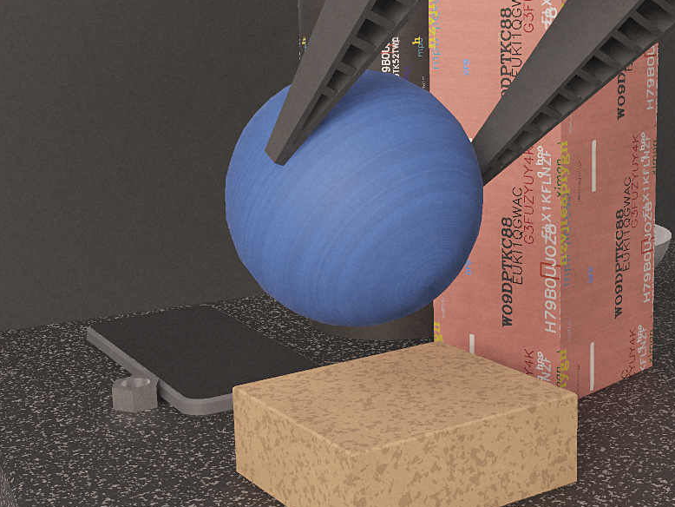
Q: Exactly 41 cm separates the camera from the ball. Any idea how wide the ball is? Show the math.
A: Depth = 41.0 cm (your figure)
Edge pixels: (228, 225), (480, 176)
Apparent span = √((480 - 228)² + (225 - 176)²) = 257 px
Focal length ≈ 1210 px
Actual span = depth × apparent span / focal length = 41.0 × 257 / 1210 = 8.7 cm
